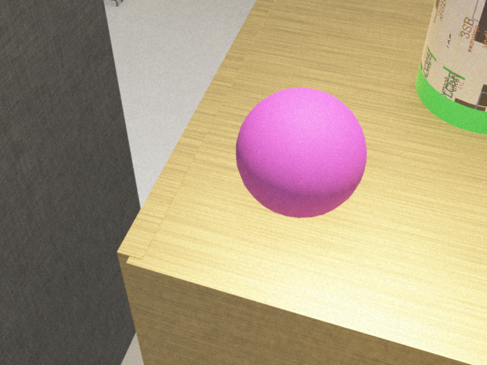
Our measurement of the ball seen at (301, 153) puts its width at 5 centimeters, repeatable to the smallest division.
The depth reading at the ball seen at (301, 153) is 22 centimeters.
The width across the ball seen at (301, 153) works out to 5 centimeters.
